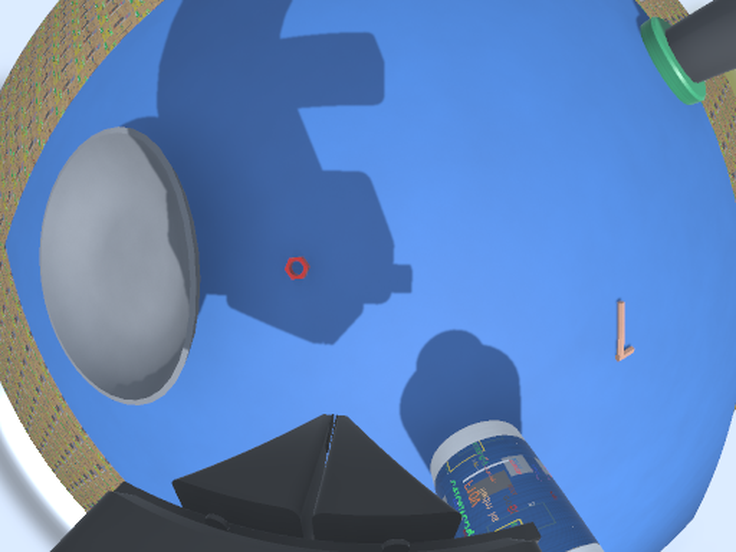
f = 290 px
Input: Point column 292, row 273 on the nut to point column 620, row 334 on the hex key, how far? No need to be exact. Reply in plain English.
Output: Between point column 292, row 273 on the nut and point column 620, row 334 on the hex key, the distance is 0.2 meters.
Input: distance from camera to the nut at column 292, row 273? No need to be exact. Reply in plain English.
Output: The nut at column 292, row 273 has a depth from the camera of 0.13 meters.
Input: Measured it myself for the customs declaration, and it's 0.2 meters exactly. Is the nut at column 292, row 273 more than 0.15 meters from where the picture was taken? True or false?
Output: true
